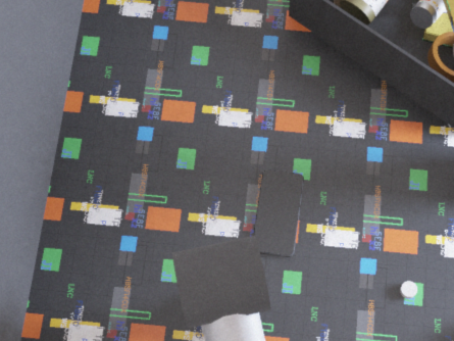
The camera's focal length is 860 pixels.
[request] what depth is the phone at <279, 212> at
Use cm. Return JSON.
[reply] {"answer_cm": 144}
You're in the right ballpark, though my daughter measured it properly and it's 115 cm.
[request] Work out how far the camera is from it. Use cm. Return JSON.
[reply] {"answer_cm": 115}
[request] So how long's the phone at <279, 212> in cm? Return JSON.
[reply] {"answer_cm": 12}
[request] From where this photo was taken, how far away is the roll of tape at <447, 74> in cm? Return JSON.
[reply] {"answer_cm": 116}
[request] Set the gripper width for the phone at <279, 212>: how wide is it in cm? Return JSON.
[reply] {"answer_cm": 5}
